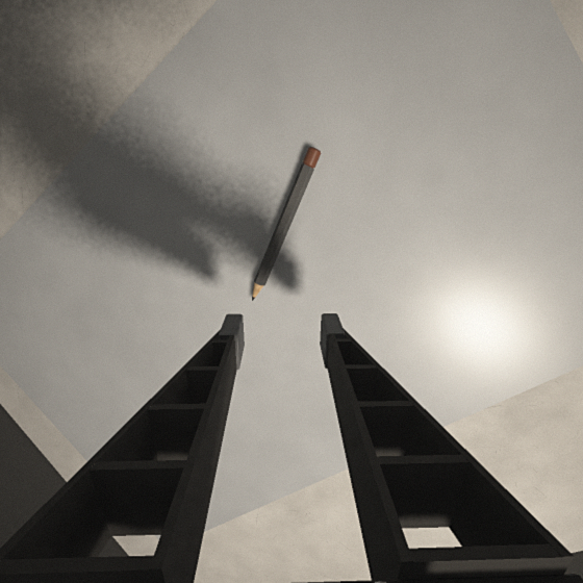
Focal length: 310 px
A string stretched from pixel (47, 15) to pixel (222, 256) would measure 18.7 cm.
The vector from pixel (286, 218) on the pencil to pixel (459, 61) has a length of 12.7 cm.
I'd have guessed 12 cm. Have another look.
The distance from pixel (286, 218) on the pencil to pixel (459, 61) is 12.7 cm.
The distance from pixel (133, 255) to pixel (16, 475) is 216.6 cm.
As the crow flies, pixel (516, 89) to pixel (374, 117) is 7.5 cm.
